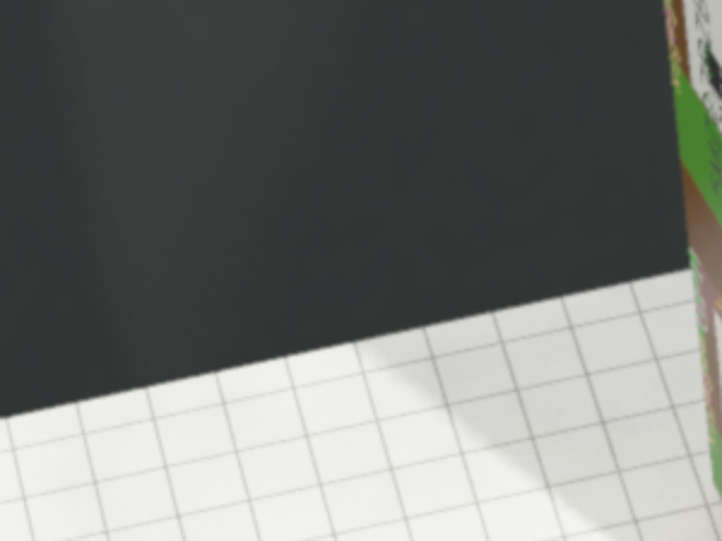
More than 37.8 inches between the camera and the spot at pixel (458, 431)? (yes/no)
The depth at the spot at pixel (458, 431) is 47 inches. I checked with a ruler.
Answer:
yes
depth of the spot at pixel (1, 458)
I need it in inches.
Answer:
Seen from the camera, the spot at pixel (1, 458) lies at a depth of 47.4 inches.
